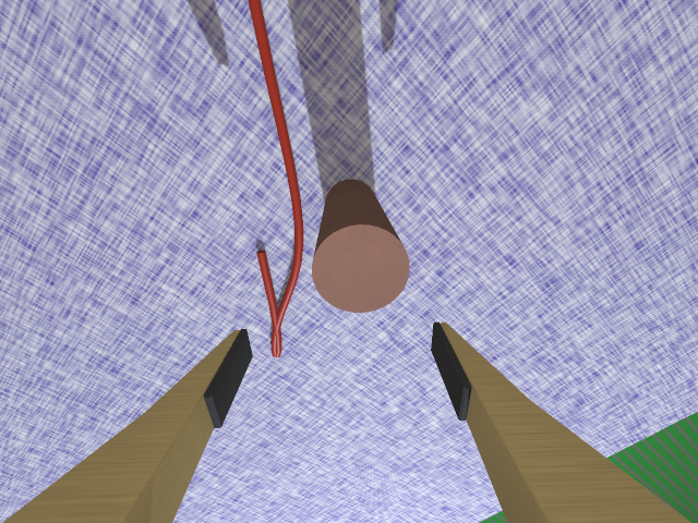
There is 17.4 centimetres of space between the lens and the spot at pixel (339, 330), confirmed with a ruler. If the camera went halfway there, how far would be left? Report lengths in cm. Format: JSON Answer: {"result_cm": 8.7}
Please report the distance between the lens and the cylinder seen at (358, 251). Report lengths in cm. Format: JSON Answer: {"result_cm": 7.2}
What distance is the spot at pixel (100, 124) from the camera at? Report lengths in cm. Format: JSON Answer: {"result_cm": 12.4}
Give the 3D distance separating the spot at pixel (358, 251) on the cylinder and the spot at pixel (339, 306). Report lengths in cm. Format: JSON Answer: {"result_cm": 1.7}
